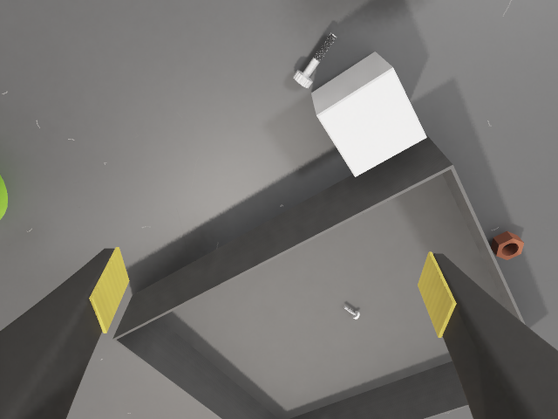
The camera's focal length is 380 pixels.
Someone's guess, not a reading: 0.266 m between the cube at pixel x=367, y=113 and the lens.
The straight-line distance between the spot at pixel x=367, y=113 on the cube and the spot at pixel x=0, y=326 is 0.393 m.
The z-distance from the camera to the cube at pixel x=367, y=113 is 0.208 m.
